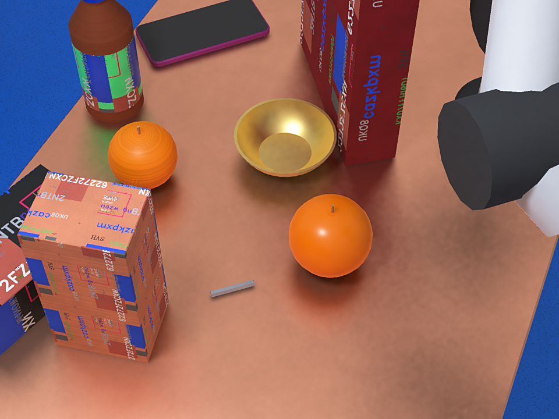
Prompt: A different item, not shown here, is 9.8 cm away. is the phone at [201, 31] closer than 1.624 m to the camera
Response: Yes.

